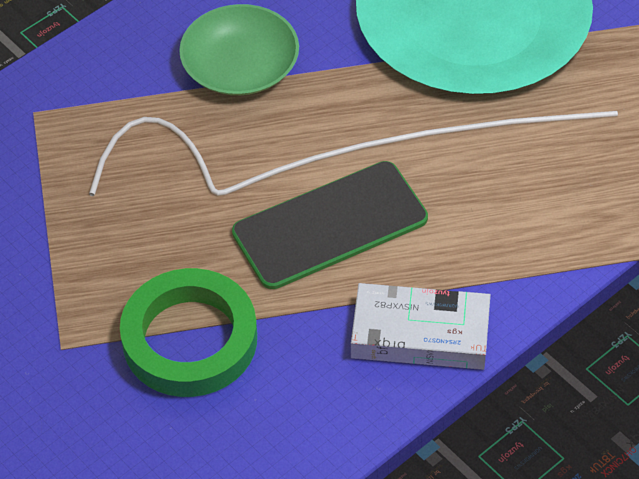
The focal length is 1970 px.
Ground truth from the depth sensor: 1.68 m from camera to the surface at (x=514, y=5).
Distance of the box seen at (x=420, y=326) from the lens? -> ~1.47 m
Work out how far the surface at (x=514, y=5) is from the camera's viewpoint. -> 1.68 m
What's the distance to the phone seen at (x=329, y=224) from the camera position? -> ~1.54 m
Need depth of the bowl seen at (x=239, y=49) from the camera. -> ~1.66 m
